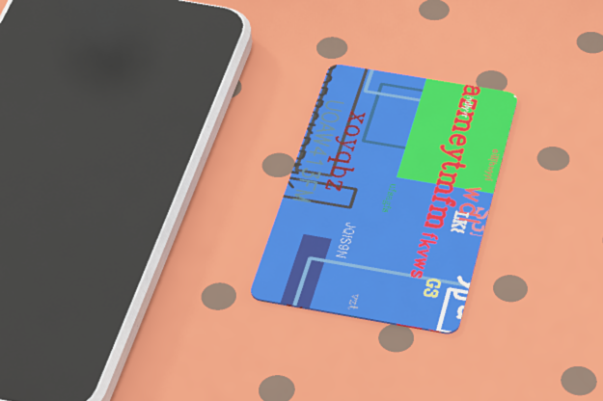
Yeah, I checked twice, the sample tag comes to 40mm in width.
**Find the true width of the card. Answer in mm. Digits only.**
54

